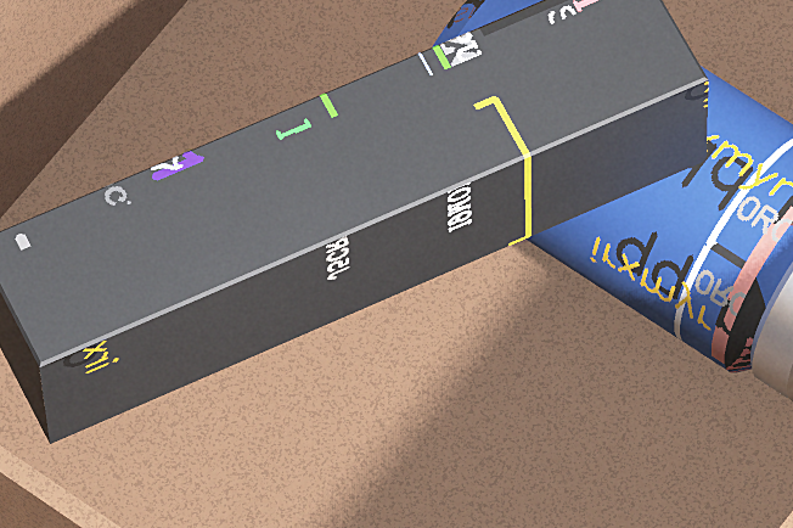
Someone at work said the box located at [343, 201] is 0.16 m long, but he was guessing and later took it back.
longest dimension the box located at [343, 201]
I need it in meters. 0.19
